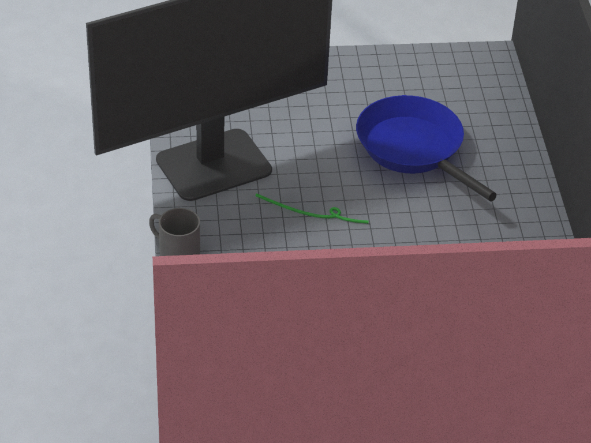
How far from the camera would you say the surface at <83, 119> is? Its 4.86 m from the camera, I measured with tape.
4.86 m.
